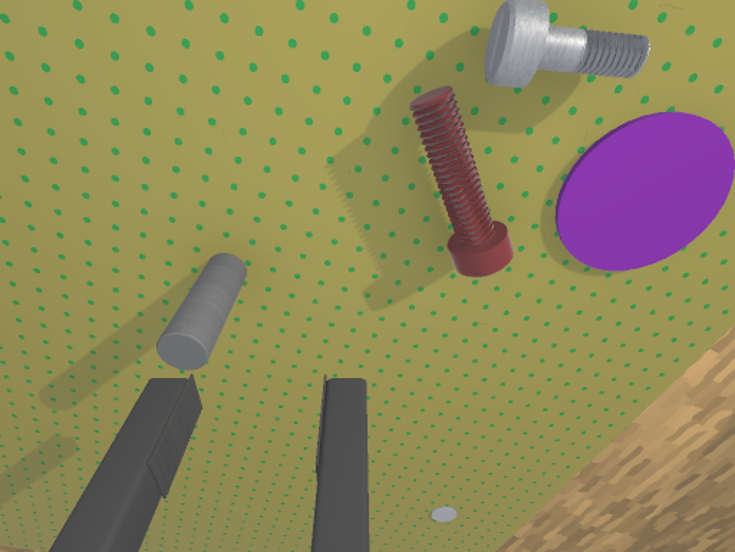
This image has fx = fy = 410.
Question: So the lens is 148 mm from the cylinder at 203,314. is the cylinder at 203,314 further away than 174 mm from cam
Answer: nope

